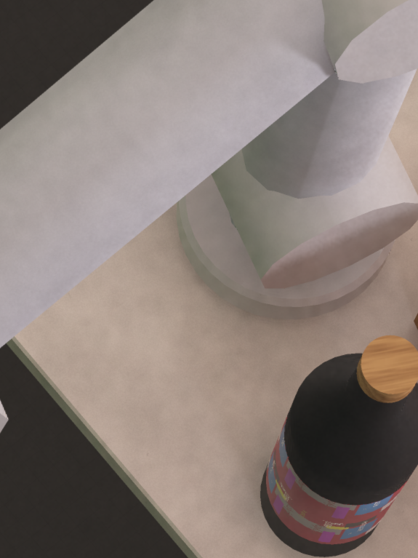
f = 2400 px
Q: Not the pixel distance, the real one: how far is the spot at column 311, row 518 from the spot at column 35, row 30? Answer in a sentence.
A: My estimate is 128.1 centimetres.
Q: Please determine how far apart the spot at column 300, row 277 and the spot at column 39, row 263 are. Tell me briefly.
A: Estimated: 34.5 centimetres.
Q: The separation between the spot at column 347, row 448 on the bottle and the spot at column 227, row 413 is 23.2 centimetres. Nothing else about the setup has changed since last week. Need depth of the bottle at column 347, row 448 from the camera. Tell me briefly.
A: 125.1 centimetres.
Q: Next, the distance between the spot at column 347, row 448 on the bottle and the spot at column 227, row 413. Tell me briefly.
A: 23.2 centimetres
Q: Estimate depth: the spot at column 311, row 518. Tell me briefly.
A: 136.3 centimetres.
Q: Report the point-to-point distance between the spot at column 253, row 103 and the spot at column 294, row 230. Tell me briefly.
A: 26.7 centimetres
